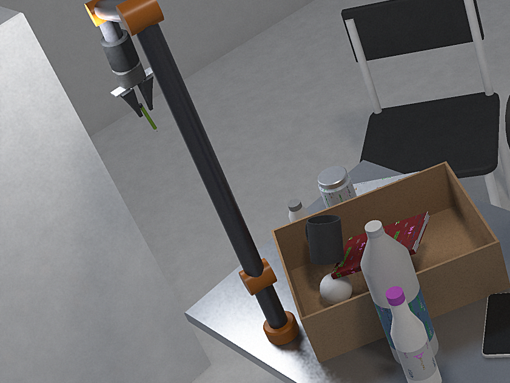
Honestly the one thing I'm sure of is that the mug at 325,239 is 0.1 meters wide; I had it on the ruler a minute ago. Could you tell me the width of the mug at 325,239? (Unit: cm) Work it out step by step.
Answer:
Actual span ≈ 10.0 cm, as given
Answer: 10.0 cm
